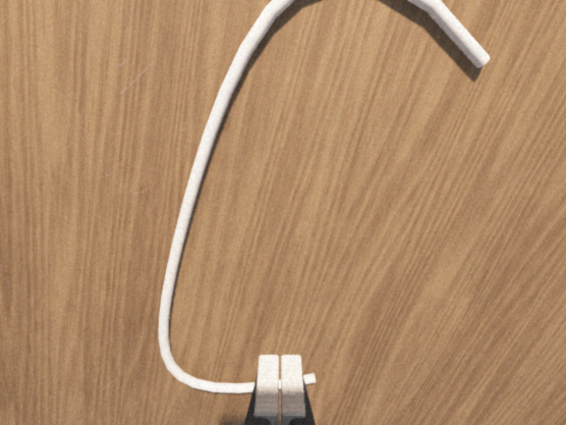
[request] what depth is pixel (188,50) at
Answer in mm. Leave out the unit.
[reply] 141
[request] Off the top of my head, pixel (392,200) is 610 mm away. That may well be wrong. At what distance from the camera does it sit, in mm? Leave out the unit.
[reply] 171
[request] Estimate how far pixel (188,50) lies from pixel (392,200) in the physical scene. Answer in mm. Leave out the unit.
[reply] 123
